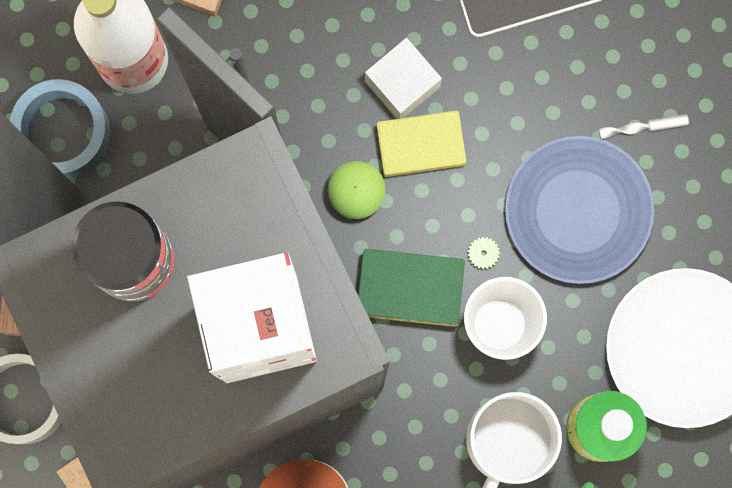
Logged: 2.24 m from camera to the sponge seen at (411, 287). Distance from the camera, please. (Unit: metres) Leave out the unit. 2.24
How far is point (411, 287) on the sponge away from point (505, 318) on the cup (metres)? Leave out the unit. 0.11
